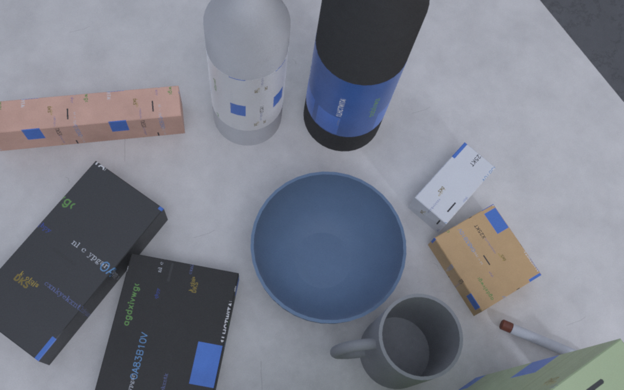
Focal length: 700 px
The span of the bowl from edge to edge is 150 millimetres.
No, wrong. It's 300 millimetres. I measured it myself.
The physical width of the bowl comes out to 300 millimetres.
